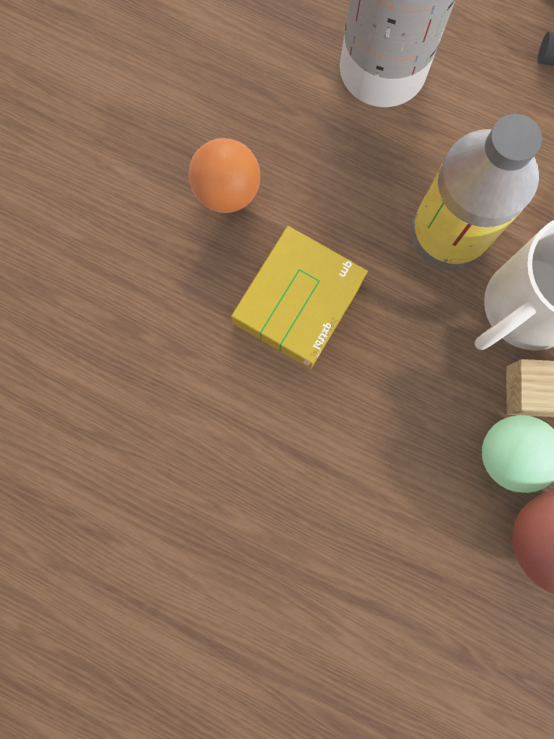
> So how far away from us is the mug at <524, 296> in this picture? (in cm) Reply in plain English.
The camera sees the mug at <524, 296> at a depth of 44.8 centimetres.
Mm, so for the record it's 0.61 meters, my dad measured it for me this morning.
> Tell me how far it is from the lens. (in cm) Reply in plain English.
Measured from the camera, the mug at <524, 296> is 61 centimetres away.
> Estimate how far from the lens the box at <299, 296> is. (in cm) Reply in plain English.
The camera is separated from the box at <299, 296> by 67.6 centimetres.
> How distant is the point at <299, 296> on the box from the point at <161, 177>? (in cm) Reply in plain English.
Measured point to point, the point at <299, 296> on the box and the point at <161, 177> are 22 centimetres apart.
